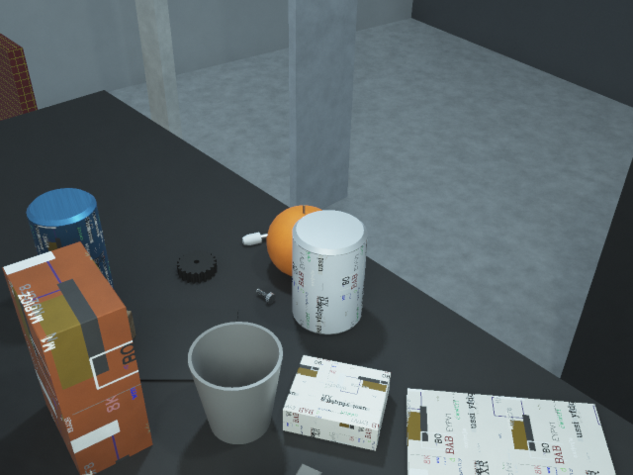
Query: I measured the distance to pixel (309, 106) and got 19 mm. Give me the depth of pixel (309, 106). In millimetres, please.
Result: About 2293 mm, going by the photo. Is 19 mm a typo?
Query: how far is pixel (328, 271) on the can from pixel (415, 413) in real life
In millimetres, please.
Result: ~152 mm.
